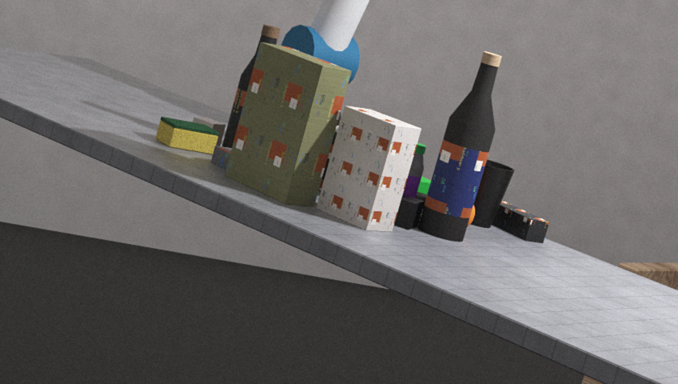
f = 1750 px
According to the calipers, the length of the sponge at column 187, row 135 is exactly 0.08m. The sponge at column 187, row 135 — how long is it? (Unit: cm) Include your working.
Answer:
Physical size ≈ 8.0 cm (your figure)
So the length is 8.0 cm.
